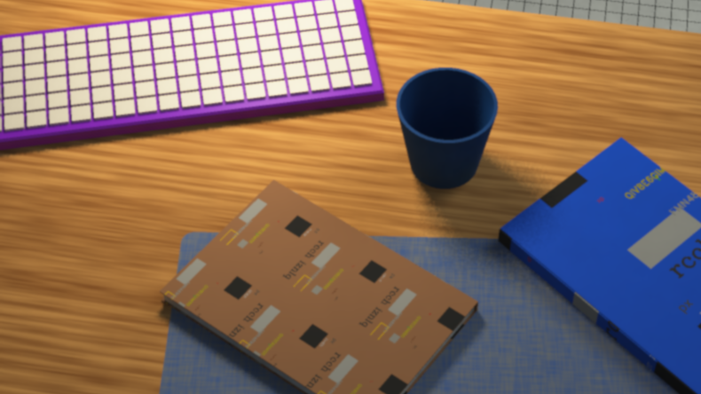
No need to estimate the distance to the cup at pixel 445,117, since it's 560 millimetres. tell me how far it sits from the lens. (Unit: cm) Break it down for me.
Distance from the camera ≈ 56.0 cm, as given
Answer: 56.0 cm
